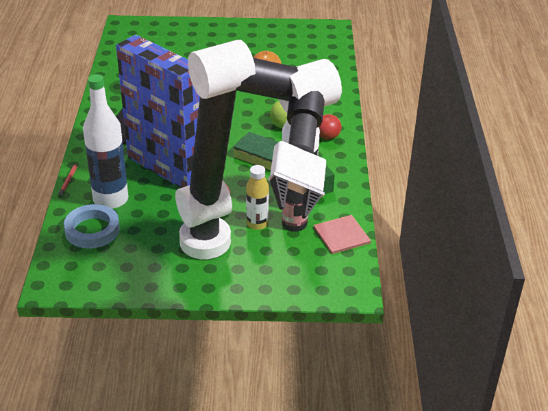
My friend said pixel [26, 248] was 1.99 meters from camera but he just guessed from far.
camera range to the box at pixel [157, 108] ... 1.94 meters
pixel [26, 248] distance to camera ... 3.14 meters
